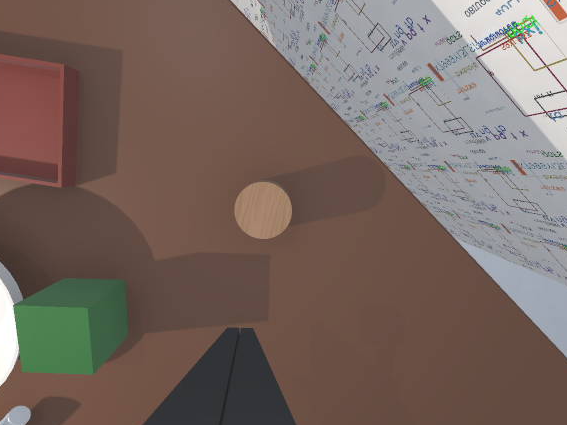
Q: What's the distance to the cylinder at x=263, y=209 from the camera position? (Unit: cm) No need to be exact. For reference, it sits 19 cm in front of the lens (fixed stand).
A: 19 cm
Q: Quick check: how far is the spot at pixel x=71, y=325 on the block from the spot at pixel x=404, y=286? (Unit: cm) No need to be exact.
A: 22 cm
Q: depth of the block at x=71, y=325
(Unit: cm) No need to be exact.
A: 18 cm
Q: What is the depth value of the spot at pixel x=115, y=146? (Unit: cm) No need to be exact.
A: 21 cm
